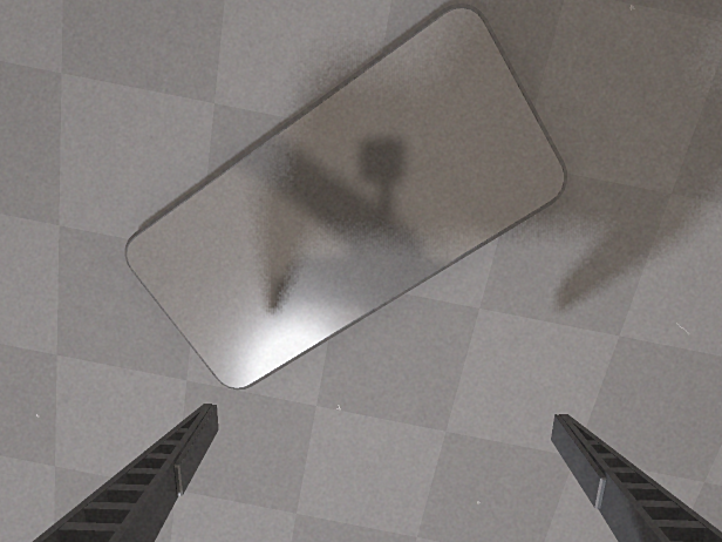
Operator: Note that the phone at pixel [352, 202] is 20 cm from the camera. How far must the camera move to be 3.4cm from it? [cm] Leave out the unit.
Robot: 16.6
